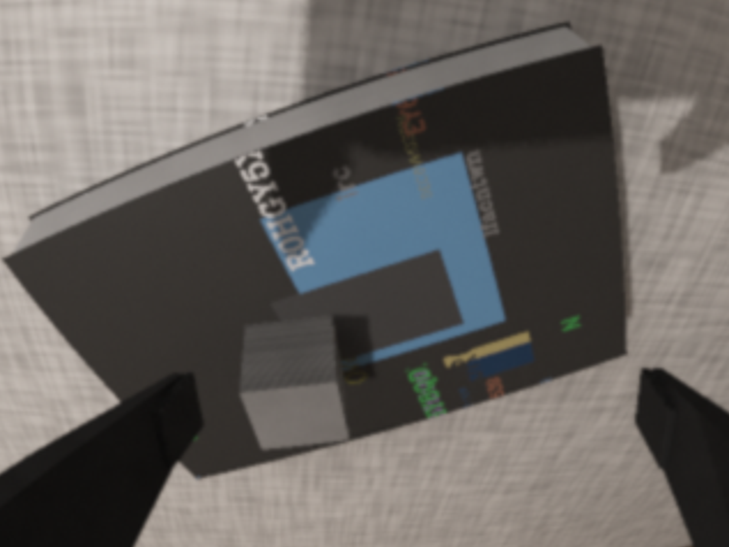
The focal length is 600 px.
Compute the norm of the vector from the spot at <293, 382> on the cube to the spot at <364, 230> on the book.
Between the spot at <293, 382> on the cube and the spot at <364, 230> on the book, the distance is 5.7 centimetres.

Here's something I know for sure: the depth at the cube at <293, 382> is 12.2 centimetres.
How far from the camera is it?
The camera sees the cube at <293, 382> at a depth of 12.2 centimetres.

